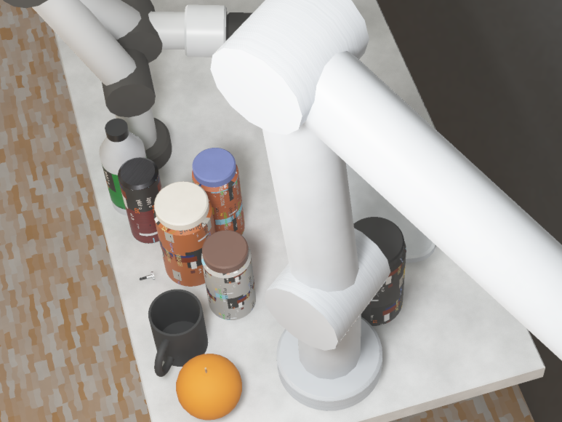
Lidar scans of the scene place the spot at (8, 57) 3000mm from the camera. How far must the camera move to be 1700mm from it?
That would be 1300mm.
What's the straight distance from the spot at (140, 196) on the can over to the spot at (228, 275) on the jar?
It comes to 170mm.
